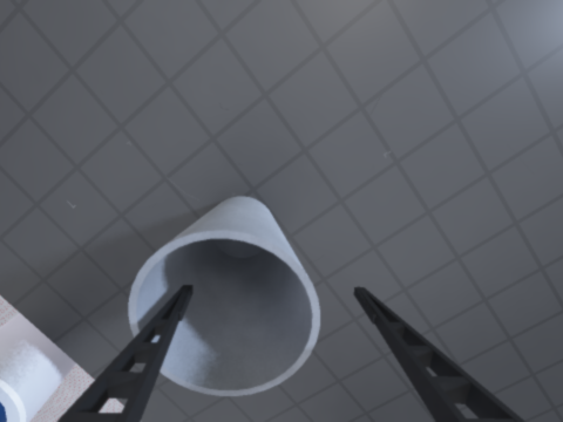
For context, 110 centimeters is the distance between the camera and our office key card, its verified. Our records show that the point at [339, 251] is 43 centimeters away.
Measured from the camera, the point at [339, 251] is 43 centimeters away.
